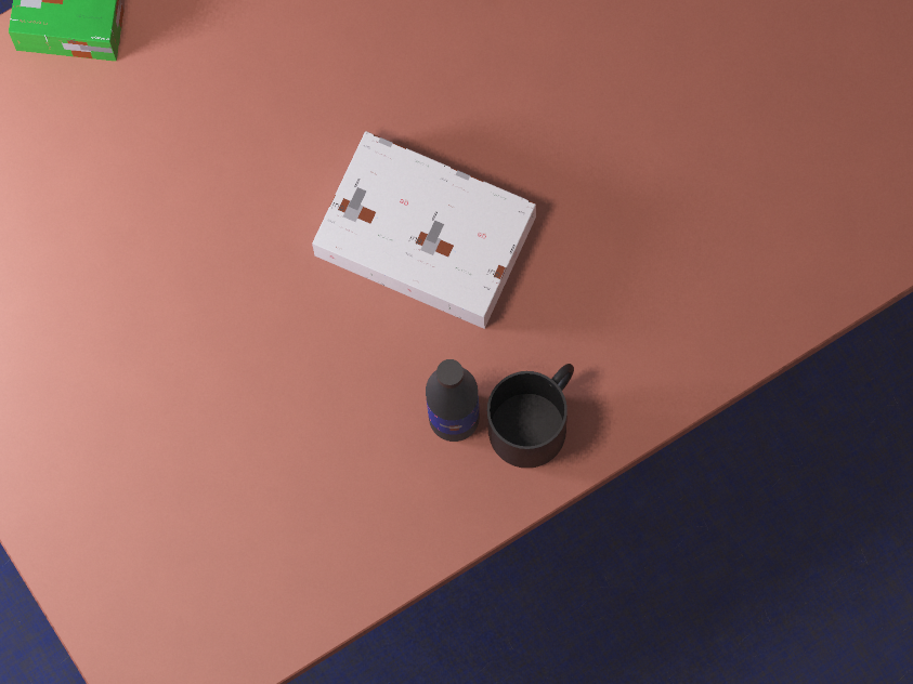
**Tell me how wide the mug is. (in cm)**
around 9 cm

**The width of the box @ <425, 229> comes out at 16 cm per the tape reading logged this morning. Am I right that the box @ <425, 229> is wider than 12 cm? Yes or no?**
yes

